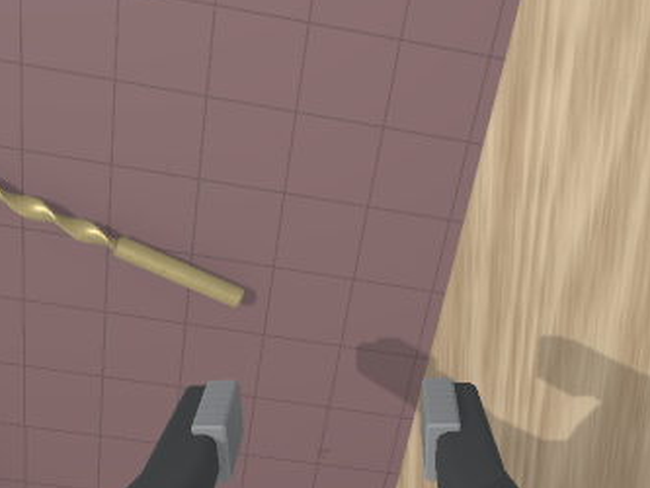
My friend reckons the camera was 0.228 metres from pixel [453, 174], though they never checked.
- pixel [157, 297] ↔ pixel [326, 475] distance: 0.078 metres
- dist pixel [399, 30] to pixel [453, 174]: 0.039 metres
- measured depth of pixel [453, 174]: 0.181 metres
